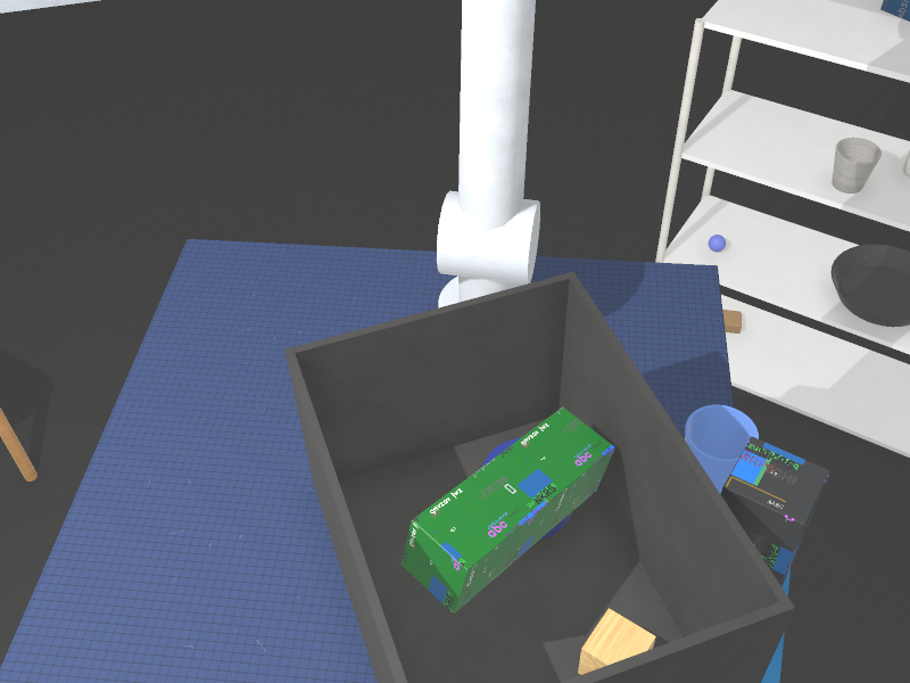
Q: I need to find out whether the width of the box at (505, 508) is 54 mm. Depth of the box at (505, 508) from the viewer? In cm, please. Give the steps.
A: Physical span ≈ 9.0 cm
Opposite edges: (477, 471), (537, 540)
Span in the image = √((537 - 477)² + (540 - 471)²) = 91 px
Focal length ≈ 990 px
Distance = focal length · physical span / span in the image = 990 · 9.0 / 91 = 97.9 cm
